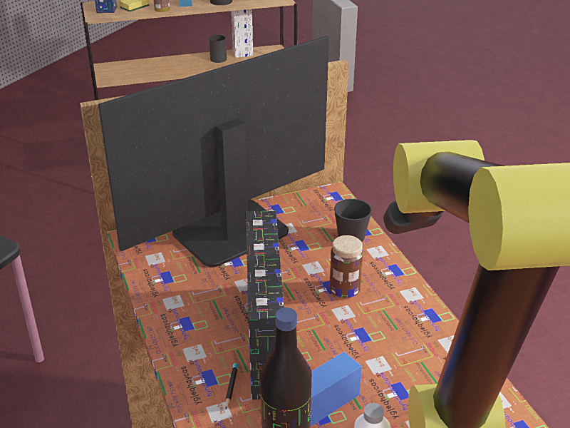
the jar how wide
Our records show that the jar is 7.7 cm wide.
7.7 cm
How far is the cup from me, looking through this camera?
~223 cm
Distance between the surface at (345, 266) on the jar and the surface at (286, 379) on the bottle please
~55.9 cm
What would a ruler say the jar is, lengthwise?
~15.8 cm
